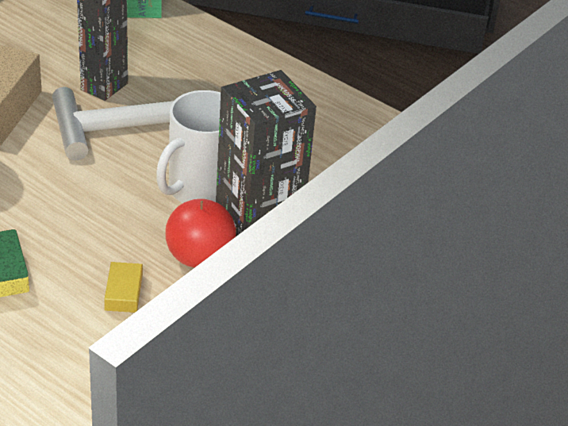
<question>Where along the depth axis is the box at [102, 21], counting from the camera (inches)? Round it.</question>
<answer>60 inches or so.</answer>
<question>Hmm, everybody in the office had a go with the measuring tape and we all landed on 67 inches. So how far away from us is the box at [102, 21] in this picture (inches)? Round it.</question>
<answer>I'll go with the given 67 inches.</answer>
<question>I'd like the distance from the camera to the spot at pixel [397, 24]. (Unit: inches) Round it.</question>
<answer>It's 144 inches away.</answer>
